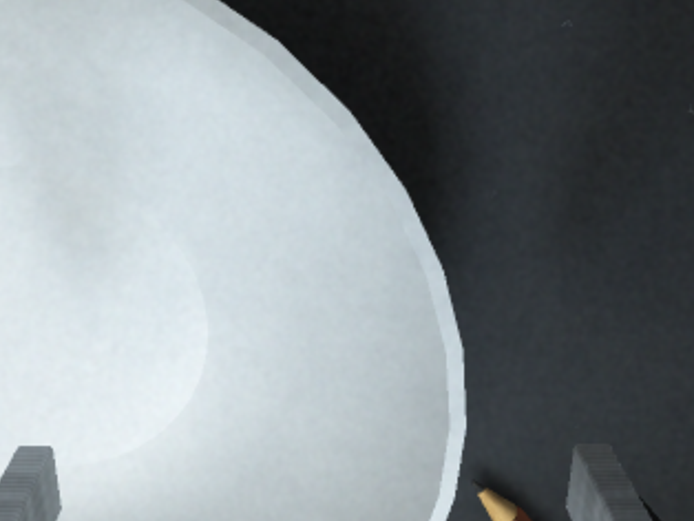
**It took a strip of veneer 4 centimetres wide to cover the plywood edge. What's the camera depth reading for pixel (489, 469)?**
~21.3 centimetres

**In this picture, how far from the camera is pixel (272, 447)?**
~19.4 centimetres

